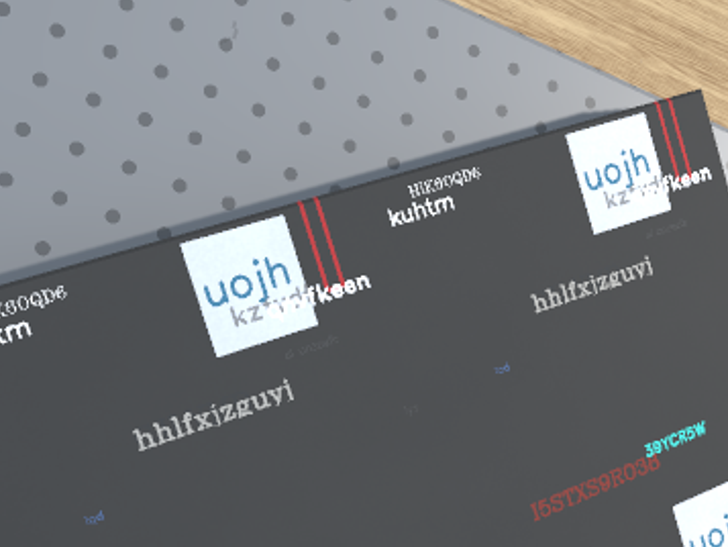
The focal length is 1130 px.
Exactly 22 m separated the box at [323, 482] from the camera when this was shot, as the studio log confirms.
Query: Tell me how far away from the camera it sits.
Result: It looks closer to 22.2 cm, so I'd double-check that 22 m.
